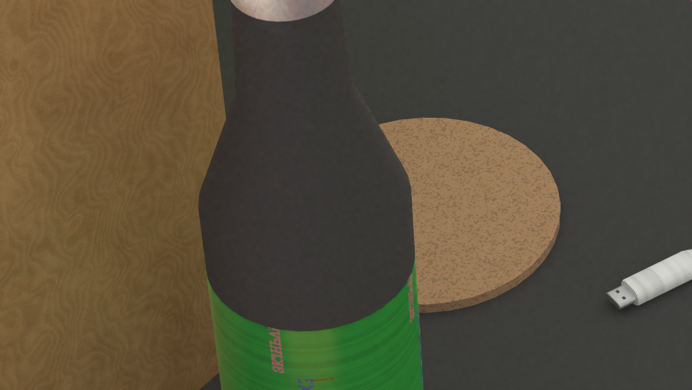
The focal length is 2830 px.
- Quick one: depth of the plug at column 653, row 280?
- 947 millimetres.
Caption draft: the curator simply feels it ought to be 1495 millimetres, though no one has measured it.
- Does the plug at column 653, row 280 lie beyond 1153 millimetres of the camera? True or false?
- False.
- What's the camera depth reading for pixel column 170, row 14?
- 833 millimetres.
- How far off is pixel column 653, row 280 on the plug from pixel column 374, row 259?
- 193 millimetres.
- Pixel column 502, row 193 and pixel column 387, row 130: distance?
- 53 millimetres.
